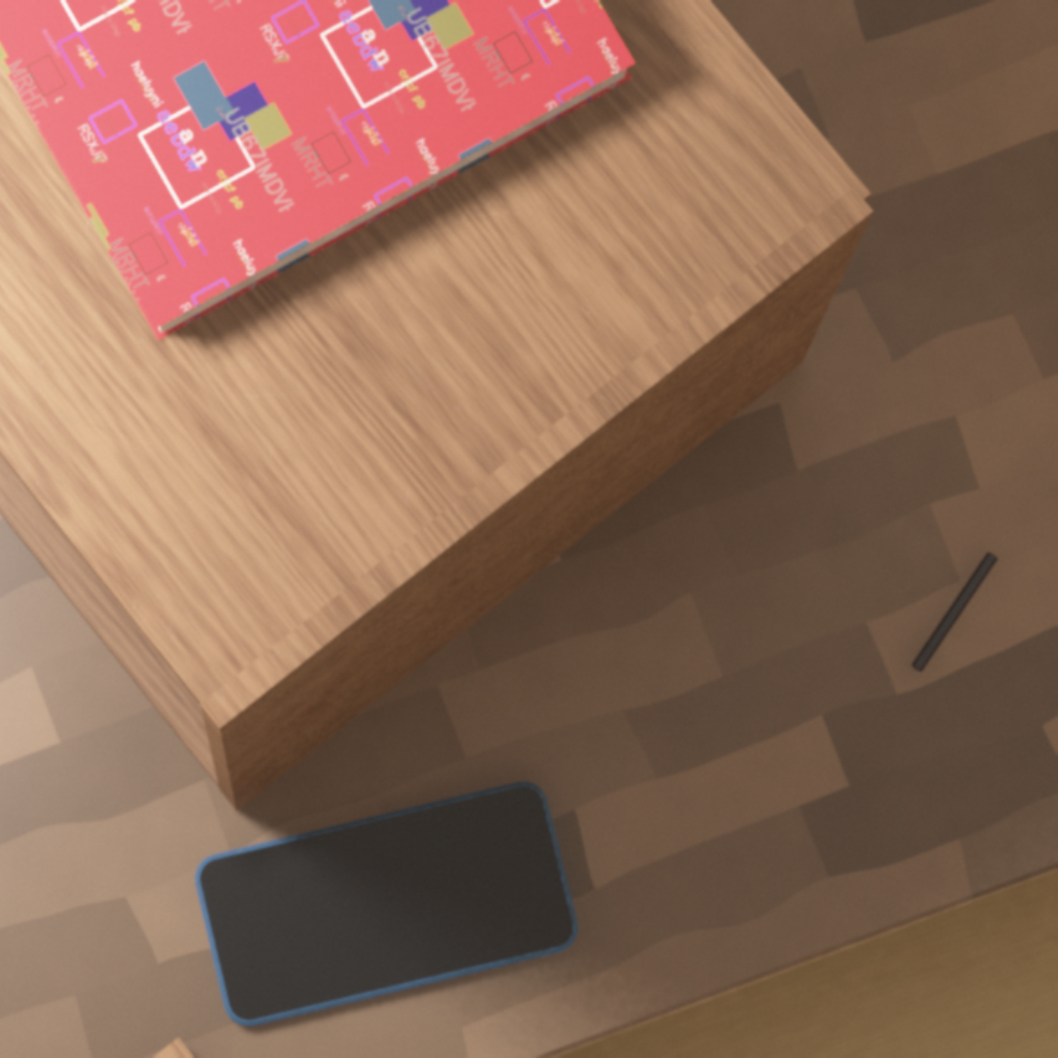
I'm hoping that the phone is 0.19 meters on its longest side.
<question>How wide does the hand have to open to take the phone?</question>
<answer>around 0.07 meters</answer>
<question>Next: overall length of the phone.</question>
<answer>around 0.14 meters</answer>
